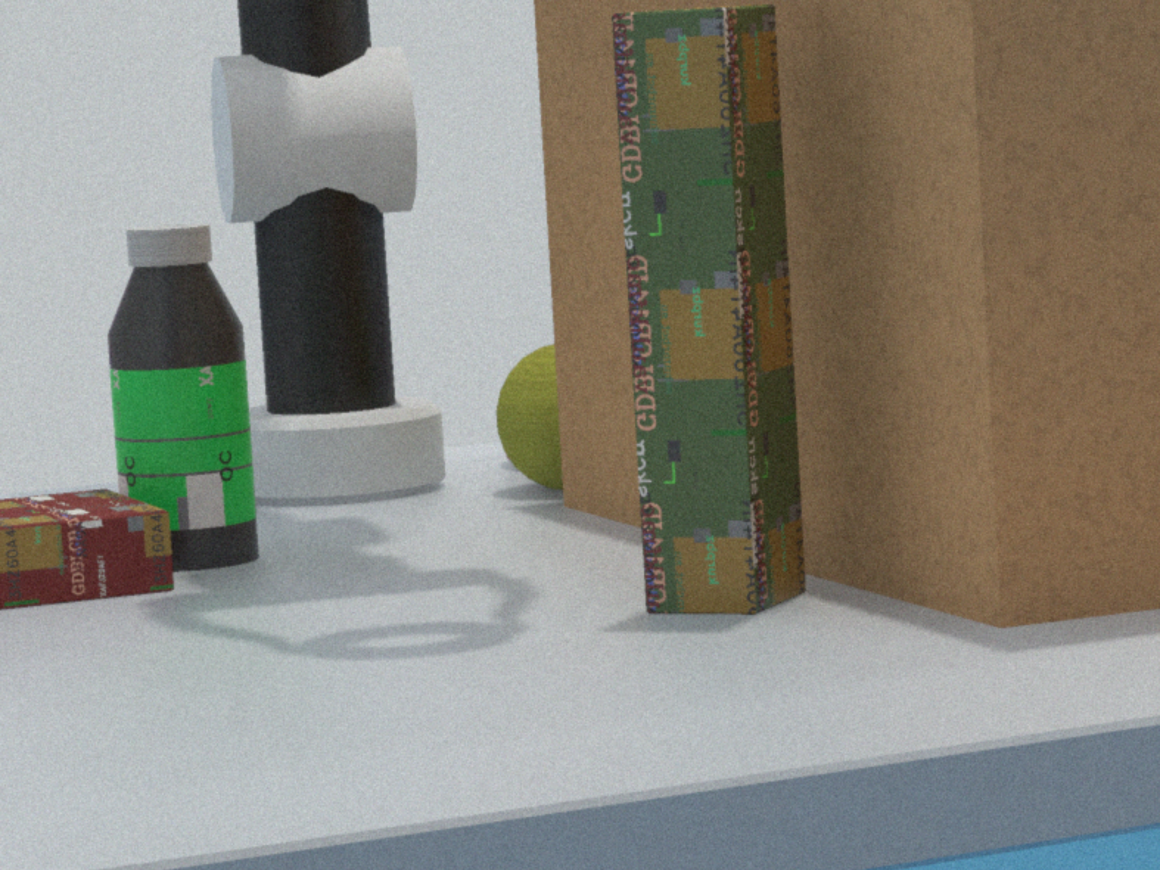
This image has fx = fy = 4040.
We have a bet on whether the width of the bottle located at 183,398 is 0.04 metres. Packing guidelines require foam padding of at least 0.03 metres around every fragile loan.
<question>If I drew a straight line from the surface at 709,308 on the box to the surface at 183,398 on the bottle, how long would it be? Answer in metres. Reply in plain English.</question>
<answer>0.26 metres or so.</answer>
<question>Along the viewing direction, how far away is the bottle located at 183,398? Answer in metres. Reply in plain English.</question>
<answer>The camera is 1.44 metres from the bottle located at 183,398.</answer>
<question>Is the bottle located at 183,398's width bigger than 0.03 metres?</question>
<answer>yes</answer>
